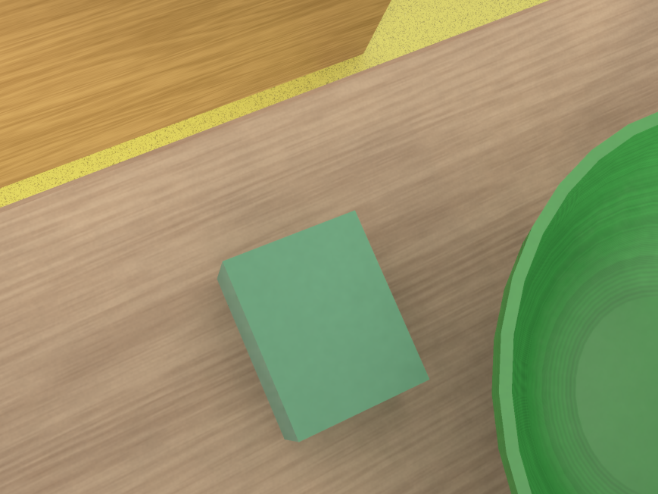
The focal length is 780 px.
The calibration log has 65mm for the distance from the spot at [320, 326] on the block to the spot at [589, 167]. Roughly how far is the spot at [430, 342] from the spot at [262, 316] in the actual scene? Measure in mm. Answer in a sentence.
I get 49mm.

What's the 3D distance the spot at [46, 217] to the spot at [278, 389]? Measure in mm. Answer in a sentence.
I get 67mm.

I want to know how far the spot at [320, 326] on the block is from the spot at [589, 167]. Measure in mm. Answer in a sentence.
That's given as 65mm.

